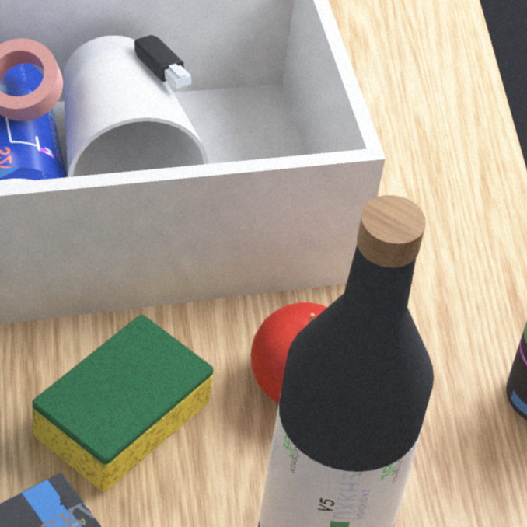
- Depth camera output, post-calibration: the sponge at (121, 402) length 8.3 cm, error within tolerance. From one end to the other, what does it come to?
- 8.3 cm, going by the figure you gave.
